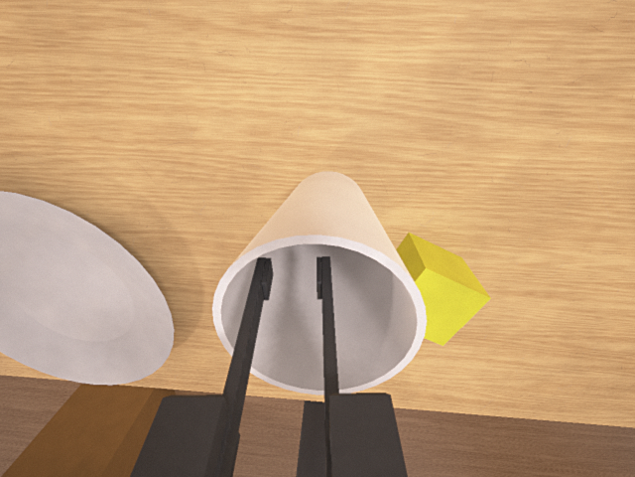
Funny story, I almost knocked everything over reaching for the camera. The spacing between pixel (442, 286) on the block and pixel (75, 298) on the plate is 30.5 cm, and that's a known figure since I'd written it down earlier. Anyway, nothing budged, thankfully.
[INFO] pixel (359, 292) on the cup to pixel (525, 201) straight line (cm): 13.4
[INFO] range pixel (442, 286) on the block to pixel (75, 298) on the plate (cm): 30.5
